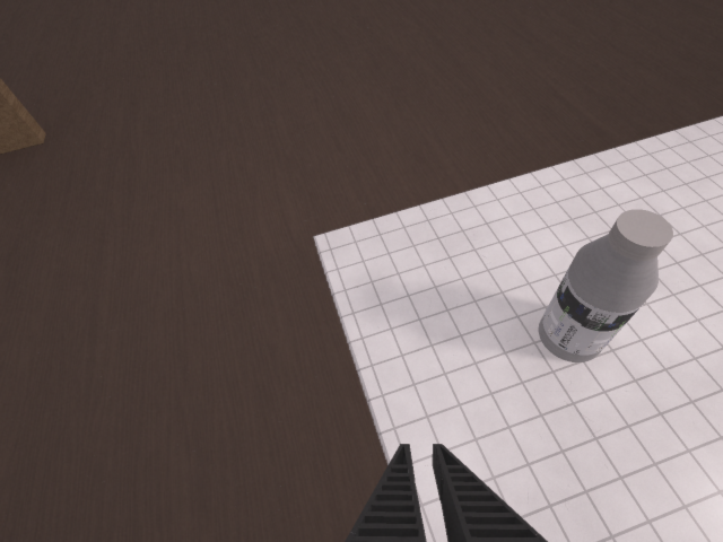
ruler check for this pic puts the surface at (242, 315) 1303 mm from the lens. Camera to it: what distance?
1303 mm.
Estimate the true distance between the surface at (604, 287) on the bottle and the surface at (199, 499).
1071 mm.
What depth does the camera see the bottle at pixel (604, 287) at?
263 mm.
